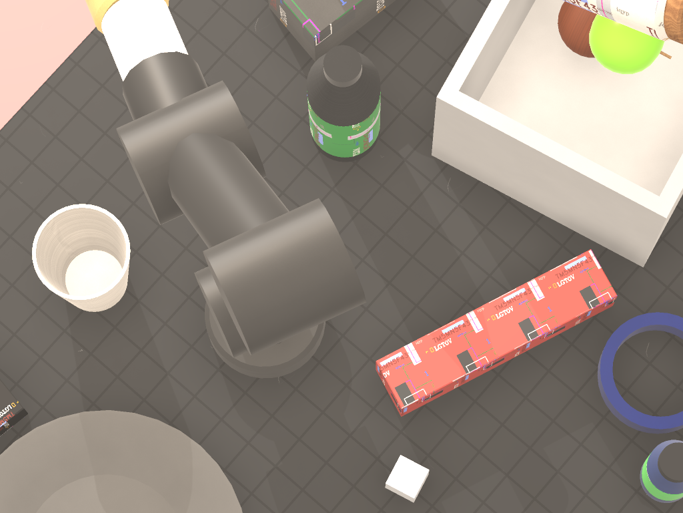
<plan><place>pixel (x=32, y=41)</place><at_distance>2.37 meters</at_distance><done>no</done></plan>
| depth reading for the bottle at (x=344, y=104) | 1.98 meters. |
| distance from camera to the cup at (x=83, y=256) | 2.1 meters. |
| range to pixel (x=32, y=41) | 3.06 meters. |
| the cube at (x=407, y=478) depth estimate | 2.03 meters. |
